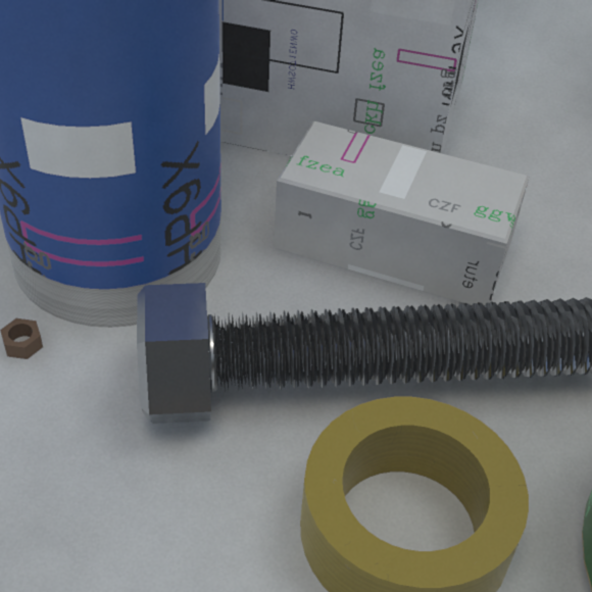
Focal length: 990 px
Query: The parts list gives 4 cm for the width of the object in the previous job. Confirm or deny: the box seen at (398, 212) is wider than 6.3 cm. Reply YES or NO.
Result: NO
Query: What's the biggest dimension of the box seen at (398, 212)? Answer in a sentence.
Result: I'd put the box seen at (398, 212) at 6.4 cm.
